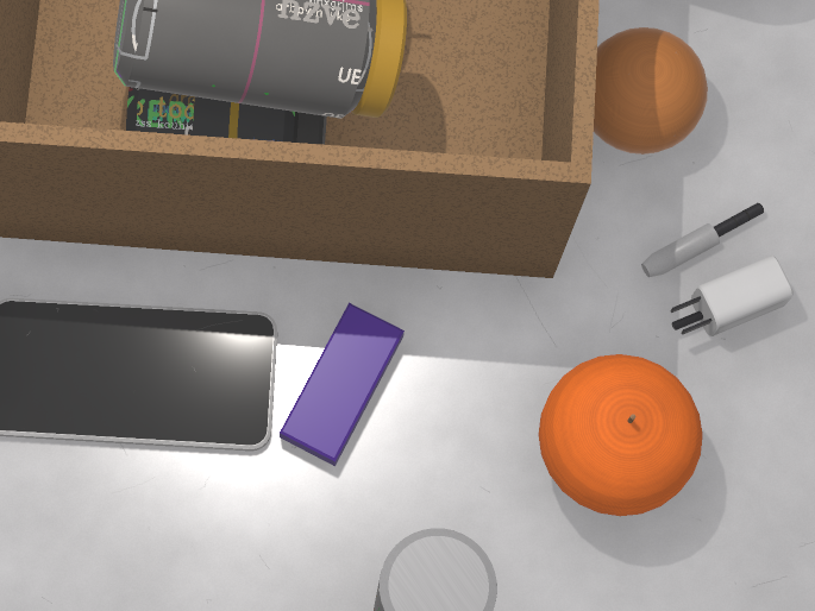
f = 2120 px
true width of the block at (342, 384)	0.034m
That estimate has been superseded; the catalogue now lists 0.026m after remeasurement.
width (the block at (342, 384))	0.026m
